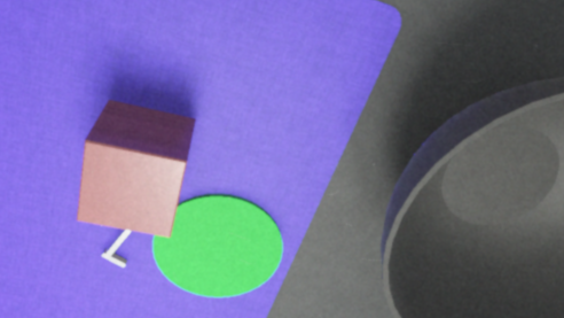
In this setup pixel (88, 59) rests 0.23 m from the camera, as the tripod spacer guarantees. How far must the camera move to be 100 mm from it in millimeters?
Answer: 130 mm.
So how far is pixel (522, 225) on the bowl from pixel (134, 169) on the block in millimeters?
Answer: 218 mm.
